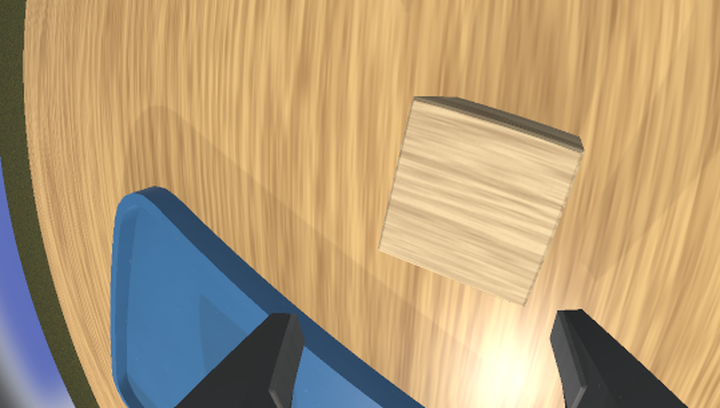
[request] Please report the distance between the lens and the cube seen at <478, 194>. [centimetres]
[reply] 9
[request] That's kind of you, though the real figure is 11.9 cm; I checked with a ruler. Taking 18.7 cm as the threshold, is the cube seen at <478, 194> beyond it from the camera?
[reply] no
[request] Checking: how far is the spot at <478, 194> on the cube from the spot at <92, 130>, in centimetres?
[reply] 33.7
